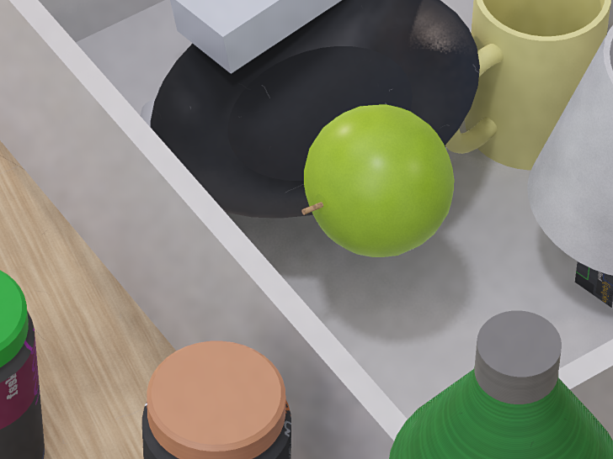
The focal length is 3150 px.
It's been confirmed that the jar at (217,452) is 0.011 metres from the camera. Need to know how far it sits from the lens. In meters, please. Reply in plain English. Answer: It looks closer to 1.29 metres, so I'd double-check that 0.011 metres.
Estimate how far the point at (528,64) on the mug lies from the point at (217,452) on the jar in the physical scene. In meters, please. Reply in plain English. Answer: I'd say 0.32 metres.
